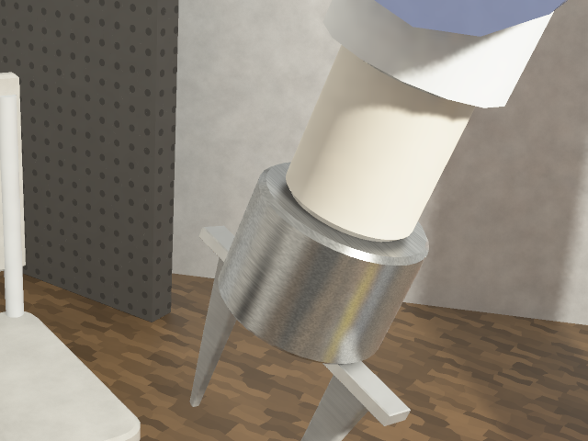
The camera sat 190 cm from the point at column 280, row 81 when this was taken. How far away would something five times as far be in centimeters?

950

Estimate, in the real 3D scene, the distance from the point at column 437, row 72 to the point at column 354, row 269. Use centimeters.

5.8

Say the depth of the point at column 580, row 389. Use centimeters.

173.4

